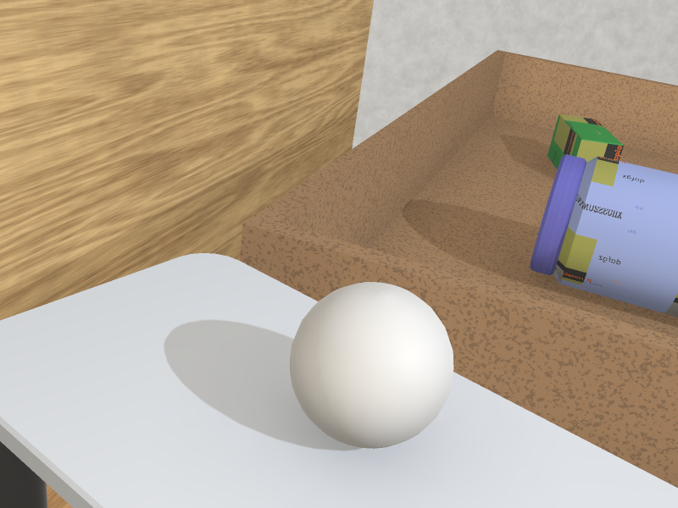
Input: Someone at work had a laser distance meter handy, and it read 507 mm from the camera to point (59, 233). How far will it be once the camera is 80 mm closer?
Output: 427 mm
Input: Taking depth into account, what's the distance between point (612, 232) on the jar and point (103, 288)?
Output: 280 mm
